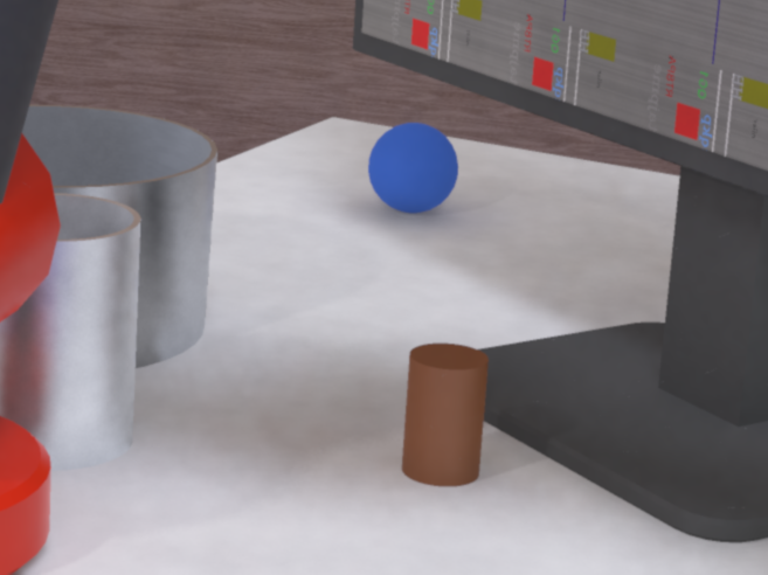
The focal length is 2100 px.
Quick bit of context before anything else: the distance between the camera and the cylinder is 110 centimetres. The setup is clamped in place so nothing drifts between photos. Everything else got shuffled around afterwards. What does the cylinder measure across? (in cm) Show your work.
Depth ≈ 110.0 cm, as given
Edge pixels: (406, 412), (483, 418)
Size in pixels = √((483 − 406)² + (418 − 412)²) = 77 px
Physical size = depth × size in pixels / focal length = 110.0 × 77 / 2100 = 4.0 cm
